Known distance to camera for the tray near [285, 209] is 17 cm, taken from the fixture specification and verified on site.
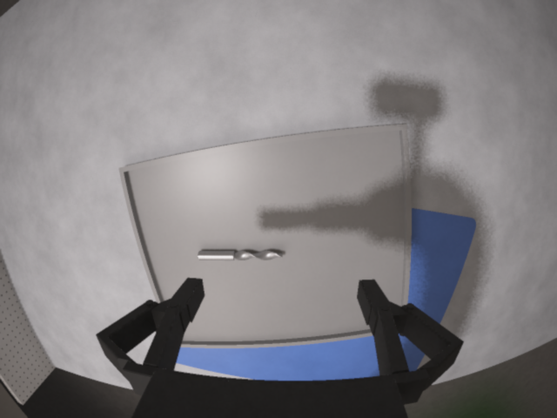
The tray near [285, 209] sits 17 cm from the camera.
